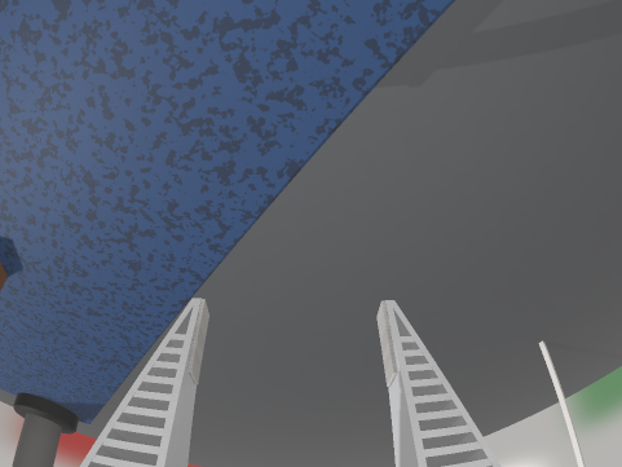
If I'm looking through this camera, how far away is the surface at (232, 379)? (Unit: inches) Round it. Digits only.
84
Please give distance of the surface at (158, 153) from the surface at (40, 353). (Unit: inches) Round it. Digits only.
10
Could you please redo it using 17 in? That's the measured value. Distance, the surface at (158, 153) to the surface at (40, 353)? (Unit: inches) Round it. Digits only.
17
